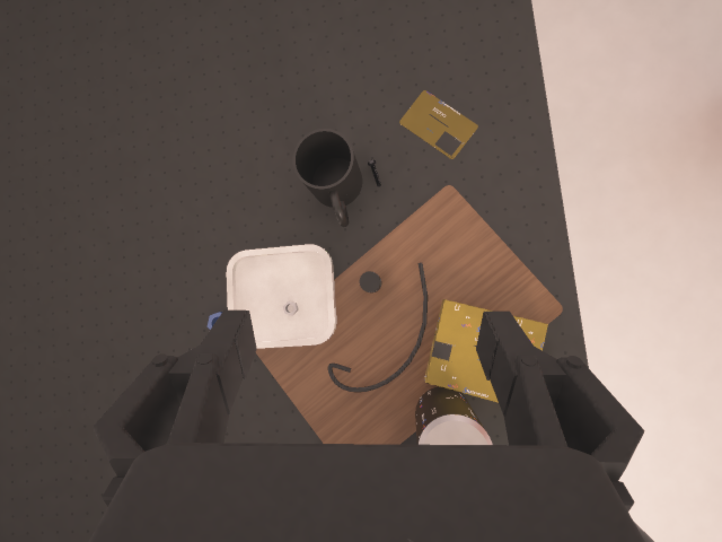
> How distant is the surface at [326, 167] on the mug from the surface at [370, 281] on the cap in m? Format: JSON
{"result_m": 0.164}
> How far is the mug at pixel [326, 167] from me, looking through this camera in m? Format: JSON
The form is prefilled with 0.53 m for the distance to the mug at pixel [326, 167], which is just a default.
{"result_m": 0.491}
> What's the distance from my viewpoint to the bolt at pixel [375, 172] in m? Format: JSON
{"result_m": 0.48}
